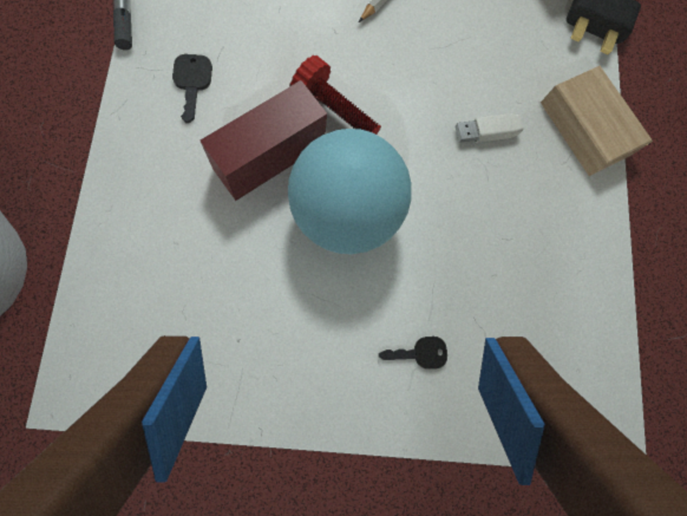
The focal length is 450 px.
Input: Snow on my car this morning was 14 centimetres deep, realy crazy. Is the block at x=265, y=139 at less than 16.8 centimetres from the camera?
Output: no
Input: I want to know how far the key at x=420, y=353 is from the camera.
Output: approximately 25.6 centimetres
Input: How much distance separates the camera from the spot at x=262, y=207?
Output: approximately 27.3 centimetres
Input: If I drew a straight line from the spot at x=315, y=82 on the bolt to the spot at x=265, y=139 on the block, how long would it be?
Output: approximately 5.8 centimetres
